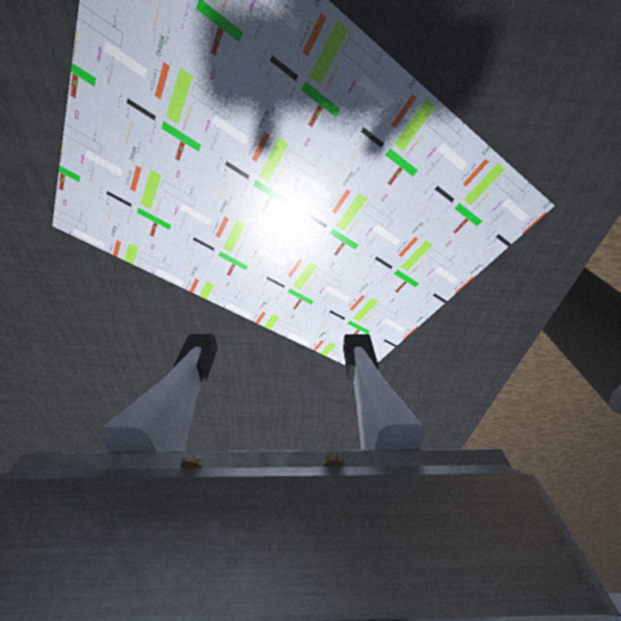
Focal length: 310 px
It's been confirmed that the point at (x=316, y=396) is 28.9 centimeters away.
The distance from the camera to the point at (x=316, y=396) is 28.9 centimeters.
